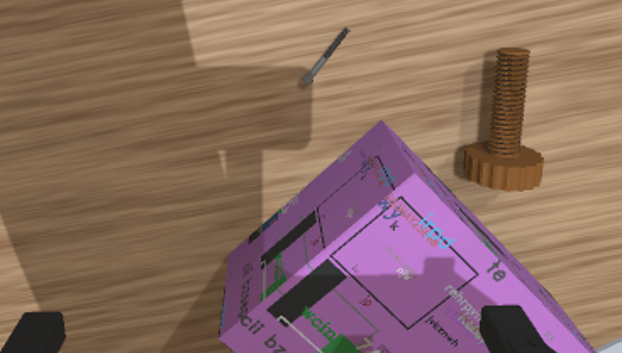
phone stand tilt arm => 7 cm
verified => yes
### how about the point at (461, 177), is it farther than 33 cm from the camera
No.

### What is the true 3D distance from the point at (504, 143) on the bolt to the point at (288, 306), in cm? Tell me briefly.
Just about 10 cm.

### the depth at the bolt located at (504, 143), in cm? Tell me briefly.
Estimated at 23 cm.

